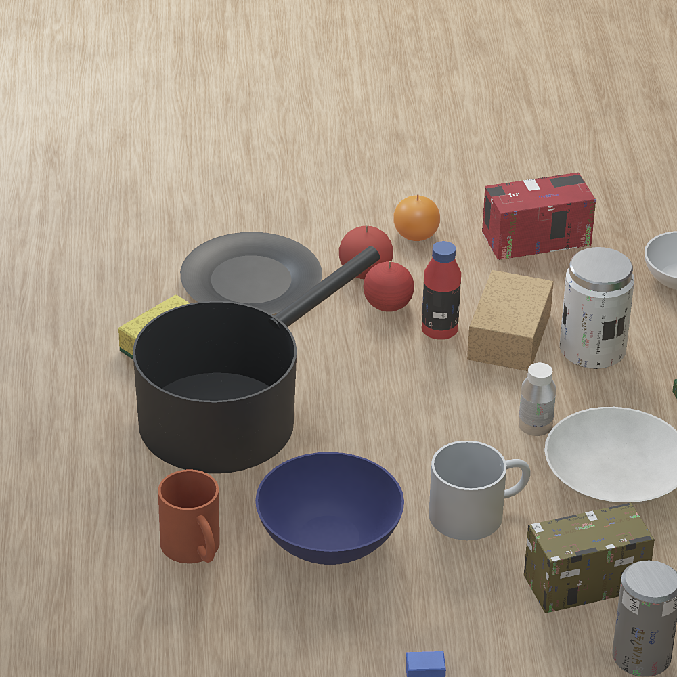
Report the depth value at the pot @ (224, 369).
3.05 m
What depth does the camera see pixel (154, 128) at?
3.5 m
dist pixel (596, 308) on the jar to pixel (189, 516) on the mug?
0.62 m
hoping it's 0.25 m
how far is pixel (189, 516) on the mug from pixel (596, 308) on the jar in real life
0.62 m
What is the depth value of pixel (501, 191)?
3.25 m
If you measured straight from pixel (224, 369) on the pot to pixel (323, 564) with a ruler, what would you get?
0.39 m
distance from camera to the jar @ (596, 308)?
3.01 m
